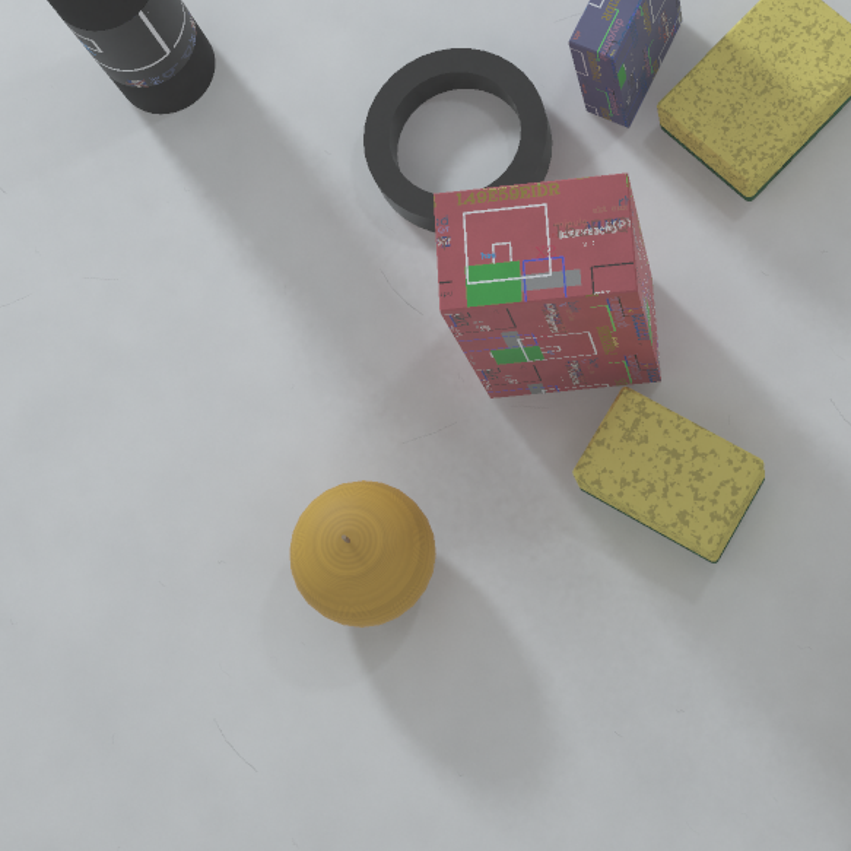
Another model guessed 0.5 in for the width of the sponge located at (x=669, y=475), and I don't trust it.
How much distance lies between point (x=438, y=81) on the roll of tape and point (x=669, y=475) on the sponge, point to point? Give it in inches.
10.8 in
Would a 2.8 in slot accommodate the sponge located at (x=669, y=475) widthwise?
yes
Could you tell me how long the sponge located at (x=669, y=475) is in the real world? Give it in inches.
3.5 in
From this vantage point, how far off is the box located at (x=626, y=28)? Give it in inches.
41.7 in
